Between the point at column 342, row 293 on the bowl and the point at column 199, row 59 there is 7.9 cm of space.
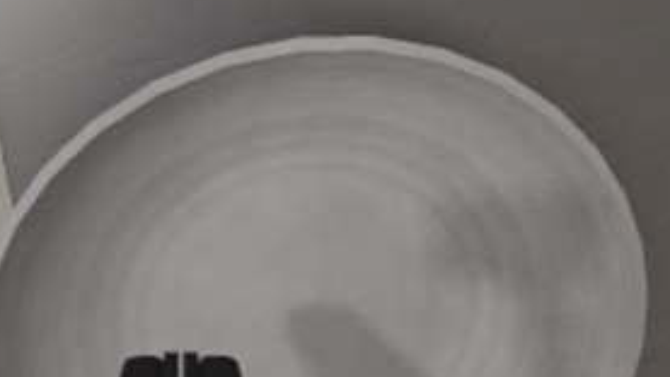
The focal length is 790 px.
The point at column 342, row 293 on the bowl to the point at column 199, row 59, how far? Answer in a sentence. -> The vector from the point at column 342, row 293 on the bowl to the point at column 199, row 59 has a length of 7.9 cm.
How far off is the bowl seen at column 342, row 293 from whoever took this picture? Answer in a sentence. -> In camera coordinates, the bowl seen at column 342, row 293 has a depth of 22.8 cm.
